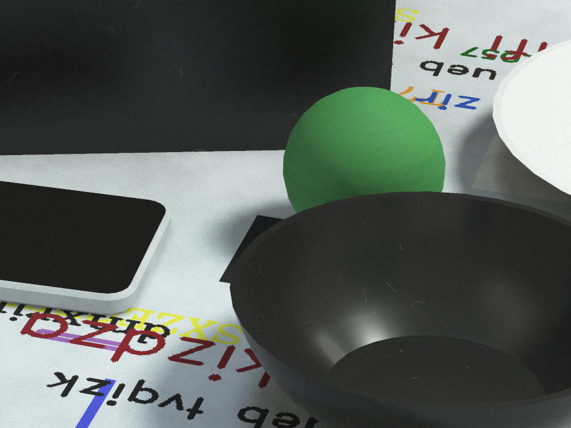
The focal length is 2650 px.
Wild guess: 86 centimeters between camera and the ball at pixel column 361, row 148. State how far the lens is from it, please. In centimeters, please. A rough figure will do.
90

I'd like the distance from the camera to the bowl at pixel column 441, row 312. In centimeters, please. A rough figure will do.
88

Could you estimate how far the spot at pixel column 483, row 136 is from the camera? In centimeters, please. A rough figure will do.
101

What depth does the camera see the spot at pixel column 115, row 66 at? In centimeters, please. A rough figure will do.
97

